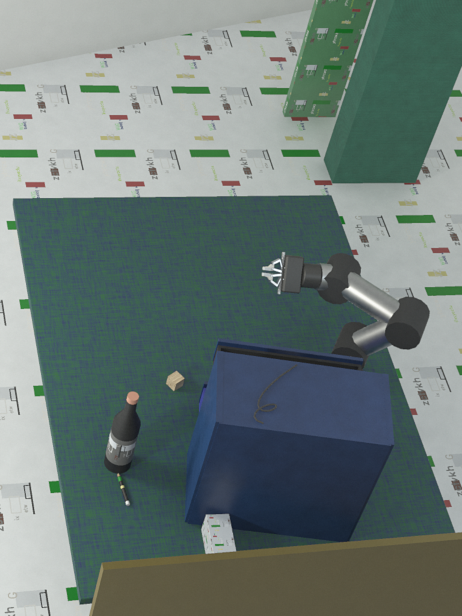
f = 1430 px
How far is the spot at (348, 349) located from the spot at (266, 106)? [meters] 2.22
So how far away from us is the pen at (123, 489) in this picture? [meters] 3.93
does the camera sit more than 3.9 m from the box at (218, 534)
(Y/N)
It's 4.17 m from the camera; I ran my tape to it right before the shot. Y
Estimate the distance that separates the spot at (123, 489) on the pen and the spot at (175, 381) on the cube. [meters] 0.45
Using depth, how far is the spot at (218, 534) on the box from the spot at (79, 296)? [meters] 1.05
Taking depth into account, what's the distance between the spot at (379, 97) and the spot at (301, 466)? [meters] 2.5
